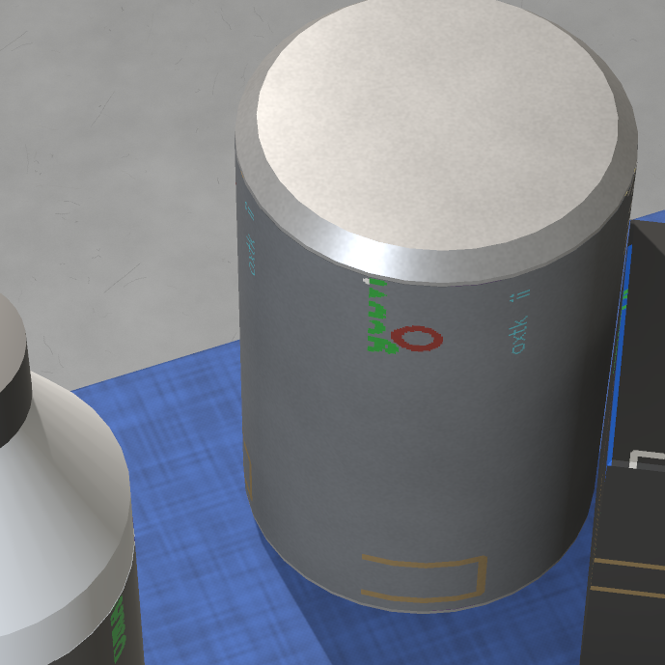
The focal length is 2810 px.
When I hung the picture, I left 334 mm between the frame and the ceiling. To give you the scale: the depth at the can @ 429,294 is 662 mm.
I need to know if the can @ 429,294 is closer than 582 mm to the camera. No
